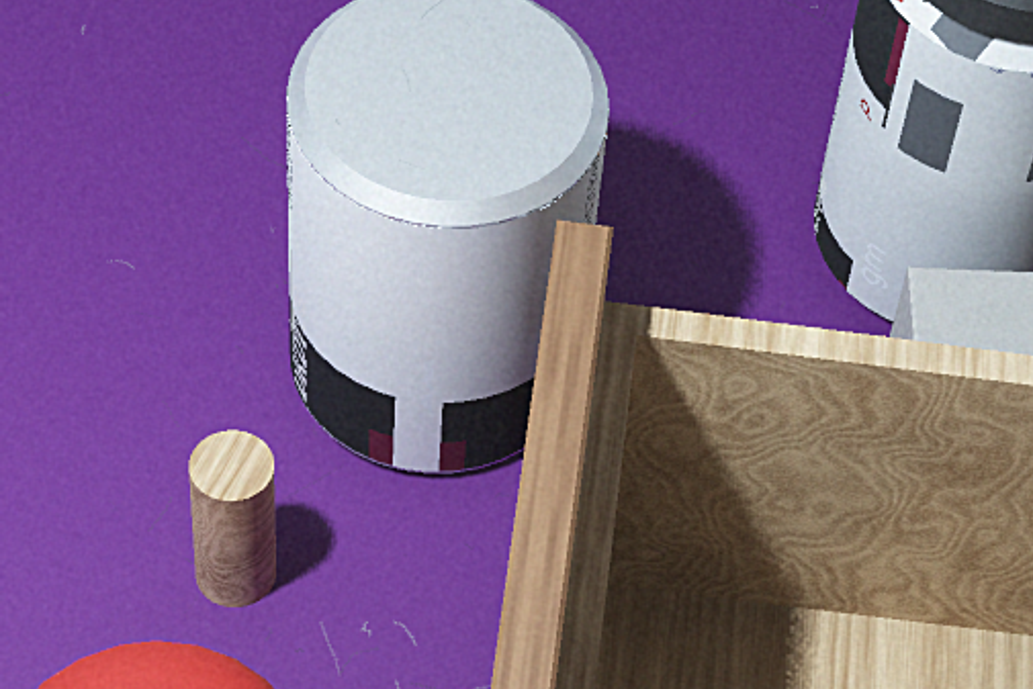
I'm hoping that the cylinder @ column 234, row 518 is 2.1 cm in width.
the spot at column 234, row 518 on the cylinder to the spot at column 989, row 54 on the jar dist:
20.8 cm
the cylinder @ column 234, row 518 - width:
1.9 cm
